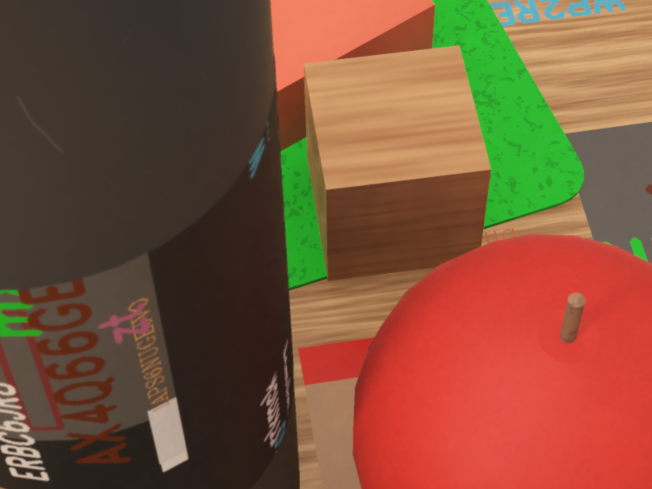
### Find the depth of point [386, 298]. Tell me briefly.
The range from the camera to point [386, 298] is 299mm.

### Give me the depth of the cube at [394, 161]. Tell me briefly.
The camera sees the cube at [394, 161] at a depth of 278mm.

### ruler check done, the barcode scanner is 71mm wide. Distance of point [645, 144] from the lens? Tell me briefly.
Seen from the camera, point [645, 144] lies at a depth of 320mm.

